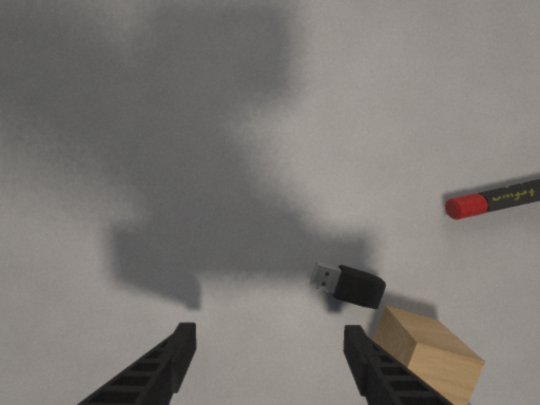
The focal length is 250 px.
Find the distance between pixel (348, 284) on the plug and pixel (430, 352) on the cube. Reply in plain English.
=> In the real scene, pixel (348, 284) on the plug and pixel (430, 352) on the cube are separated by 3.9 centimeters, point to point.
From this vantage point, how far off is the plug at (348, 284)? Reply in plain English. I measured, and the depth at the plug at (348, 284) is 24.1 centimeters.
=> The z-distance from the camera to the plug at (348, 284) is 24.1 centimeters.
